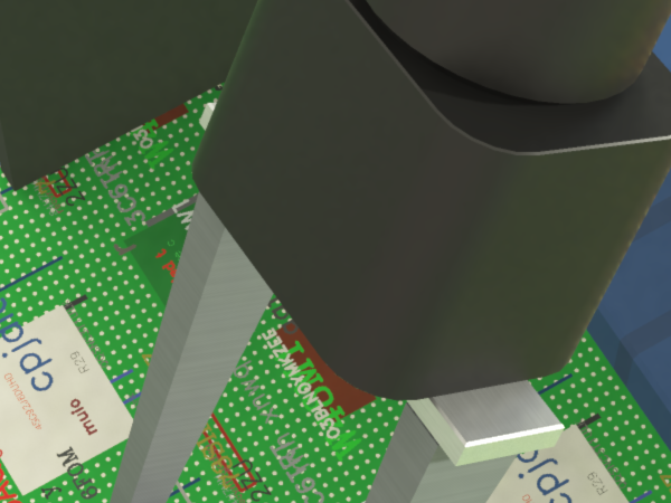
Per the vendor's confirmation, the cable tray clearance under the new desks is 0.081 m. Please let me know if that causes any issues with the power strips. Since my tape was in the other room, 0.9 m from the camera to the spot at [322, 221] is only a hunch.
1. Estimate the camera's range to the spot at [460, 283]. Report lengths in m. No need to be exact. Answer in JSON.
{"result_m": 0.55}
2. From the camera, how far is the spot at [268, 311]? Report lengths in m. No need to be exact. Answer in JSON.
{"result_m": 2.11}
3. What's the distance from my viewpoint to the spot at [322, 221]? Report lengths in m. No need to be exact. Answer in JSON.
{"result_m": 0.56}
